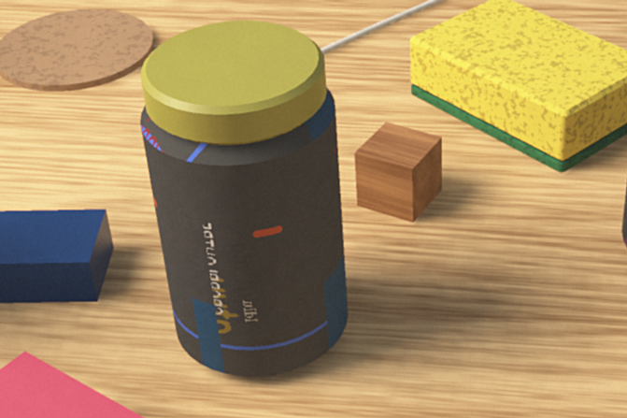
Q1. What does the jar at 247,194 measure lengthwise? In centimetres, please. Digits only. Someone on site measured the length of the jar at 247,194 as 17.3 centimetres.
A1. 17.3

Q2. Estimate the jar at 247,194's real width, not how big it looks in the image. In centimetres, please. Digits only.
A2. 8.7

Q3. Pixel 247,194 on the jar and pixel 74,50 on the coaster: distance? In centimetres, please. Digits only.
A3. 40

